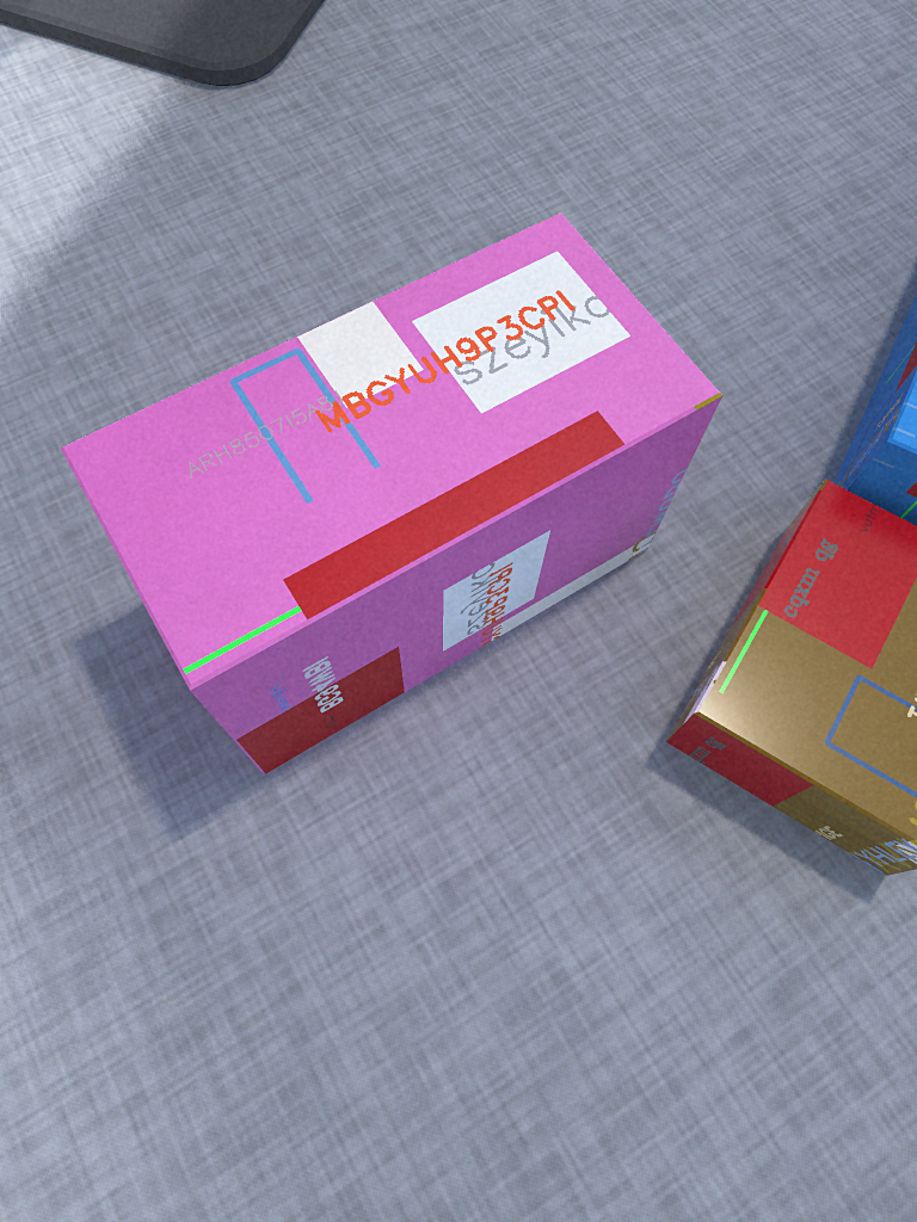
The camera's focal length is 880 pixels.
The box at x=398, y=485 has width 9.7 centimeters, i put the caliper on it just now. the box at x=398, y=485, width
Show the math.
Physical size = 9.7 cm (your figure)
No estimate is needed, so the answer is 9.7 cm.
